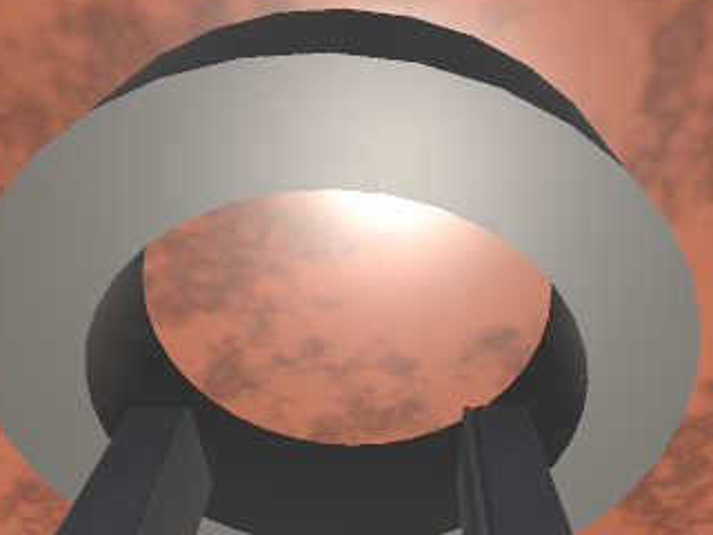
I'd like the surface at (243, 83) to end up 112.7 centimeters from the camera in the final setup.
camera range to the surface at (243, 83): 6.4 centimeters
